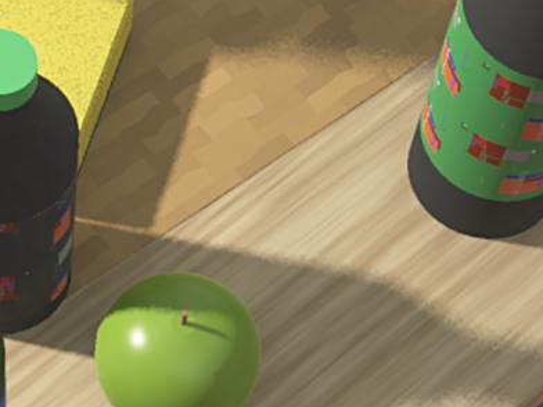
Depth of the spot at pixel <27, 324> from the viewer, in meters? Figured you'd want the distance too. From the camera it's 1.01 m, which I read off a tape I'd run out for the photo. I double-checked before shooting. 1.01 m
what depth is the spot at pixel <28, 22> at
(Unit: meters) 1.05 m
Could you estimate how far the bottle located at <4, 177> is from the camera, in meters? 0.89 m
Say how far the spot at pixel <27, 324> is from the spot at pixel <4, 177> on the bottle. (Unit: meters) 0.14 m
